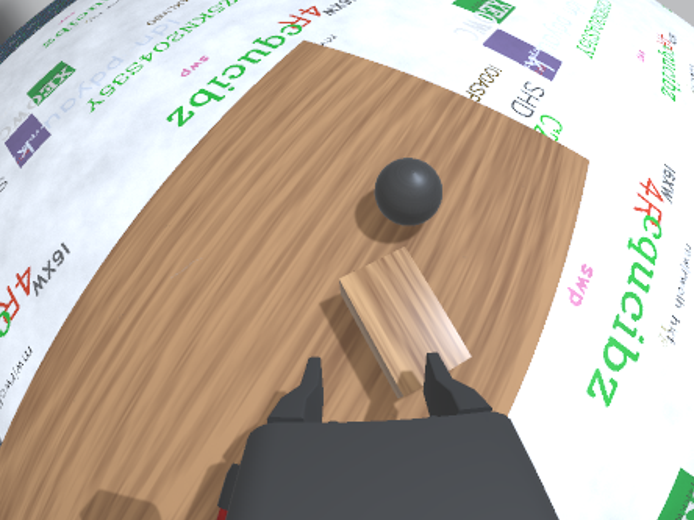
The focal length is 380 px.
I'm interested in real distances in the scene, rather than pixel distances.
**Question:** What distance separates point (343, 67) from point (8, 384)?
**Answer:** Around 39.2 centimetres.

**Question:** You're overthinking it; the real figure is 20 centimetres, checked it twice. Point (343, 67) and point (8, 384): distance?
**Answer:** 20 centimetres.

